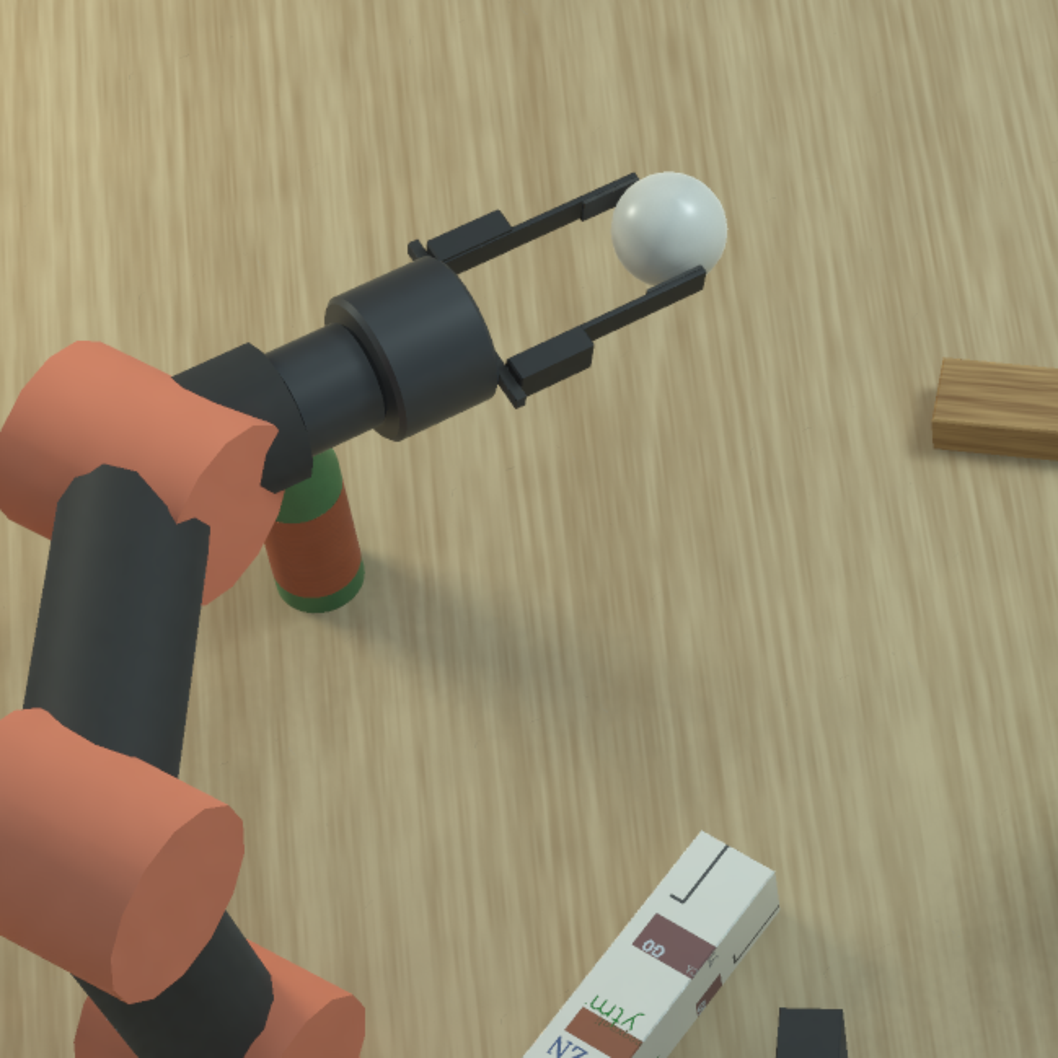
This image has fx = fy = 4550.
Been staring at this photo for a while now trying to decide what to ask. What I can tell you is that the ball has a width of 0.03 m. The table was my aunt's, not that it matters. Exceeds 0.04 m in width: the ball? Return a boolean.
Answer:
false
